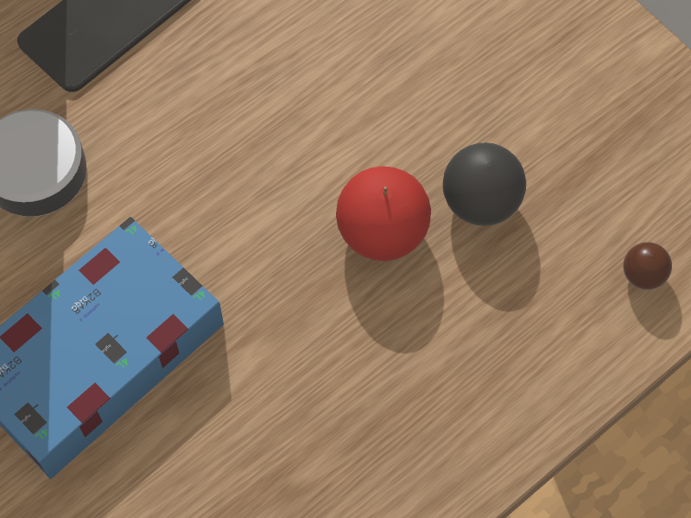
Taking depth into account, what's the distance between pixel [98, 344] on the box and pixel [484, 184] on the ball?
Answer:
12.6 inches
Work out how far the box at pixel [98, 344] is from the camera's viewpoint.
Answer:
40.7 inches
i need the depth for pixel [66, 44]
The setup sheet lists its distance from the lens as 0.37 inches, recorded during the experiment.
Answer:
Roughly 46.8 inches. The 0.37 inches figure must have the wrong number or unit.
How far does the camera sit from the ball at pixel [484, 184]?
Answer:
42.4 inches
